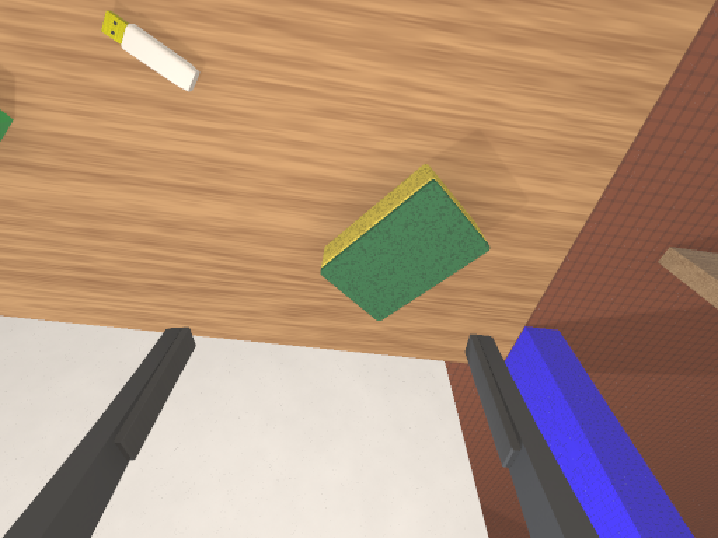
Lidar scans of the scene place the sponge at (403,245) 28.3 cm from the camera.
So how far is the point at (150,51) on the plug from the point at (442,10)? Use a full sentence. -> From the point at (150,51) on the plug to the point at (442,10) it is 20.1 cm.
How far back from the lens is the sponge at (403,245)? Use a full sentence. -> The z-distance from the camera to the sponge at (403,245) is 28.3 cm.
